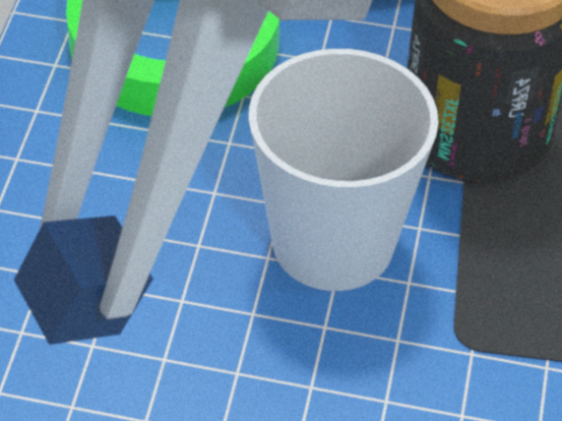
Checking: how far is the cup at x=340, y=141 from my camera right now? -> about 76.6 centimetres
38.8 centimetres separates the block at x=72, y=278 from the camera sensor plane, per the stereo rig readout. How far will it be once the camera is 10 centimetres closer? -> 28.8 centimetres
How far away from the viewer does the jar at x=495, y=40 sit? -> about 72.4 centimetres
